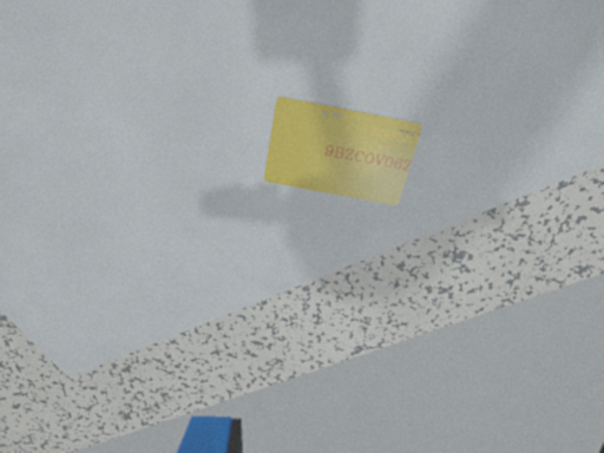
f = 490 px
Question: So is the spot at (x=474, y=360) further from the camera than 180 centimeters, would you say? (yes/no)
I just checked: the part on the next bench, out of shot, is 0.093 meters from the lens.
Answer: No.

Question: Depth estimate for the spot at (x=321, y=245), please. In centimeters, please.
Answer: Approx. 32.5 centimeters.

